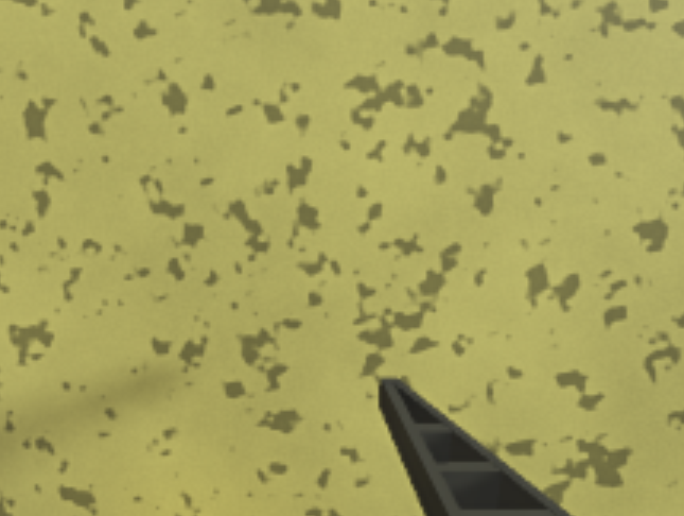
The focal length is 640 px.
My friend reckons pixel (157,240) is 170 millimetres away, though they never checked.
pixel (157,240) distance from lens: 144 millimetres
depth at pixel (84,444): 157 millimetres
